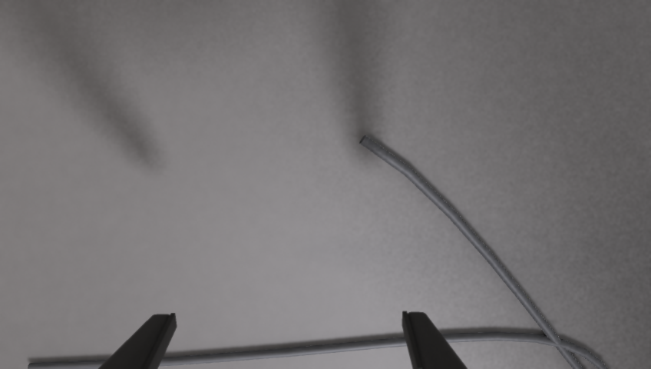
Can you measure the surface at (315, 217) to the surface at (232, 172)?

3.4 cm

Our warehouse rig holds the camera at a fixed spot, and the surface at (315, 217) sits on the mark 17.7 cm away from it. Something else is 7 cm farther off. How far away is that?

24.7 cm

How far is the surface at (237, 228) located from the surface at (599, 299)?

14.4 cm

